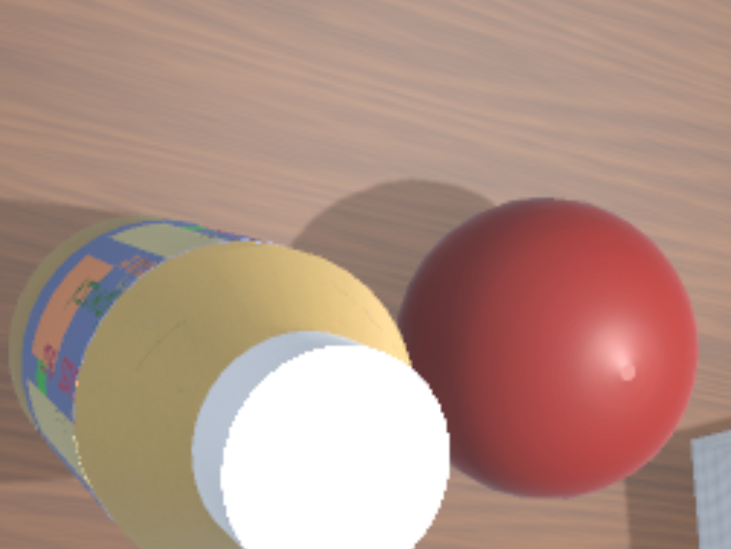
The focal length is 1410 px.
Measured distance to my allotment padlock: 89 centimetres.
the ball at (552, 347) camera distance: 24 centimetres
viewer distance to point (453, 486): 29 centimetres
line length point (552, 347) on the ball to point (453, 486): 7 centimetres
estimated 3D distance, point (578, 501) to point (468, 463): 6 centimetres
